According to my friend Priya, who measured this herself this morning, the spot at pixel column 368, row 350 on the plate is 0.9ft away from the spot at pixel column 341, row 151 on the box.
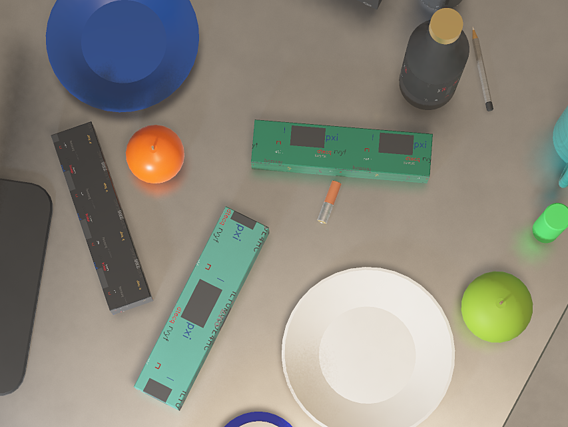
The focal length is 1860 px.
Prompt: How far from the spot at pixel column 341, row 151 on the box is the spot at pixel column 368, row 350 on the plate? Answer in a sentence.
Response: It comes to 0.9ft.

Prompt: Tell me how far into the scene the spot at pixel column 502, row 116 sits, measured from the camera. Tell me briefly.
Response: 8.6ft from the camera.

